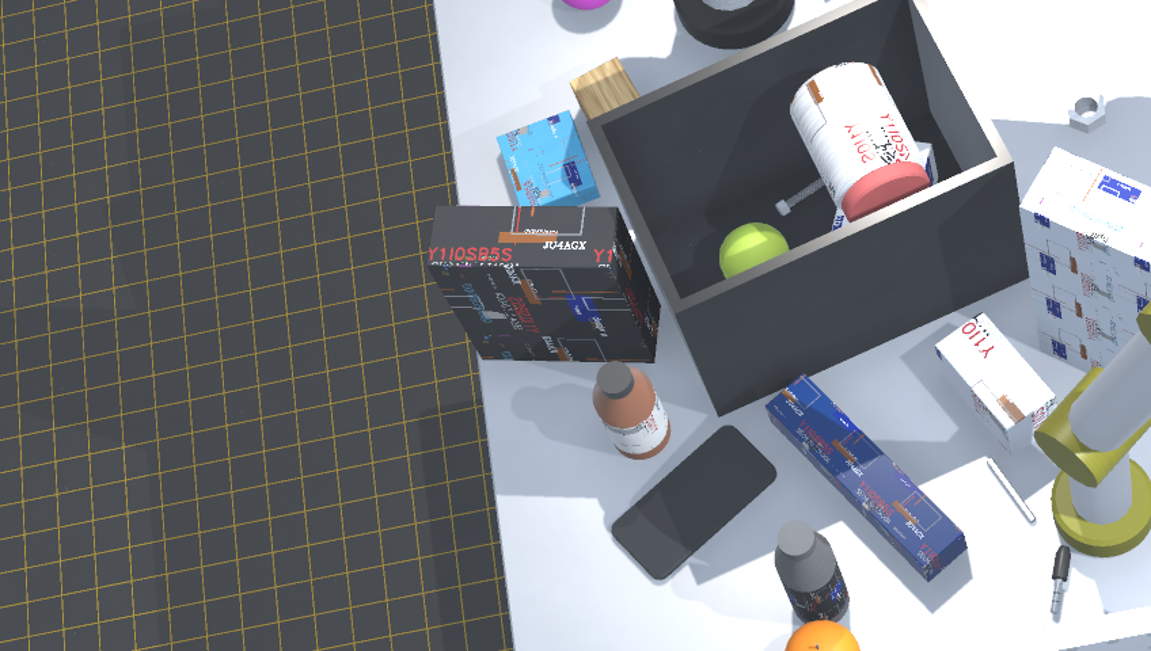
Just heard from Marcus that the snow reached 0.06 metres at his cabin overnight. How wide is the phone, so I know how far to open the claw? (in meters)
0.07 metres
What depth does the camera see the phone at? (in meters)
2.4 metres
